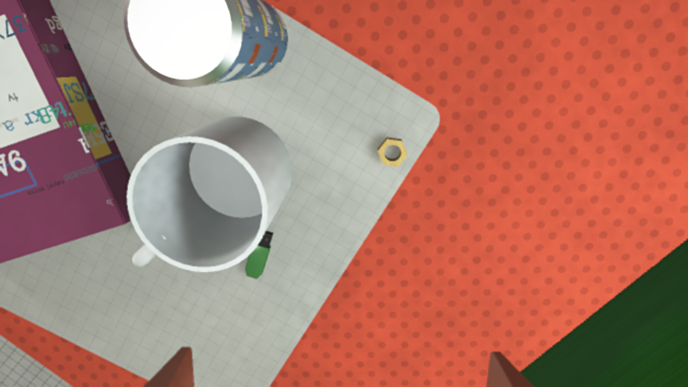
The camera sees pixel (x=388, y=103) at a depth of 0.34 metres.
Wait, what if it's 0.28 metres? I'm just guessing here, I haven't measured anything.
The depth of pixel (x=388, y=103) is 0.34 metres.
